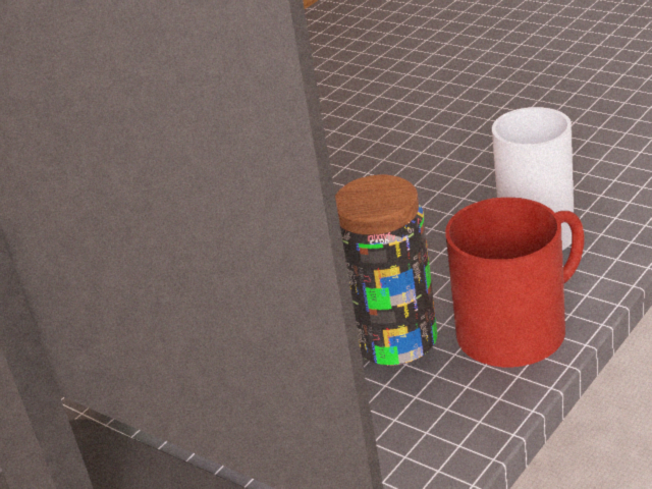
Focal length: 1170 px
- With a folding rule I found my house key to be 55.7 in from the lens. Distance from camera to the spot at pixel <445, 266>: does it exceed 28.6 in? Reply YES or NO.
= YES.
